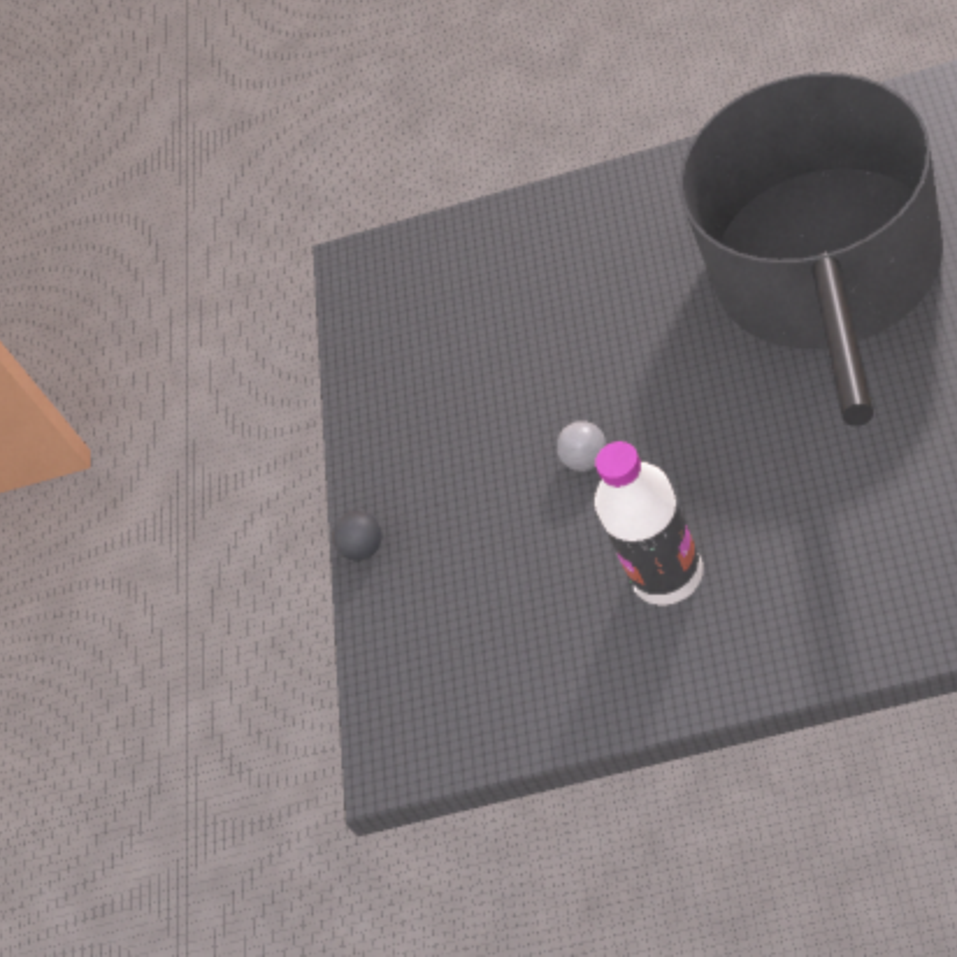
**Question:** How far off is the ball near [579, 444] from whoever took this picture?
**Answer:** 1.5 m

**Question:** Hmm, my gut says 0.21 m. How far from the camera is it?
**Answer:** 1.5 m

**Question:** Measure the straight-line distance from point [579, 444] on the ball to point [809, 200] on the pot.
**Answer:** 0.31 m

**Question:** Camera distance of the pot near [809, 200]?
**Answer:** 1.63 m

